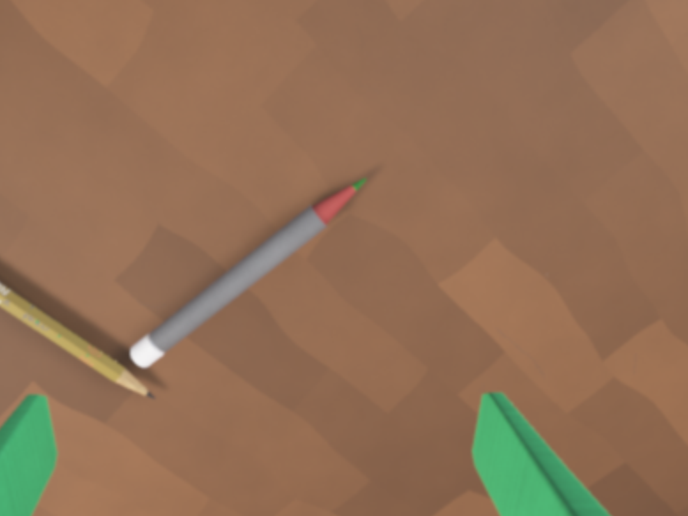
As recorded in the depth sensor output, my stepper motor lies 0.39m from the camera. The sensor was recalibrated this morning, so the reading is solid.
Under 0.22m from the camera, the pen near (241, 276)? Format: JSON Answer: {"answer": true}
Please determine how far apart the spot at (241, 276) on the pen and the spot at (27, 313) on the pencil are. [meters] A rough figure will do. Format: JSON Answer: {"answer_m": 0.08}
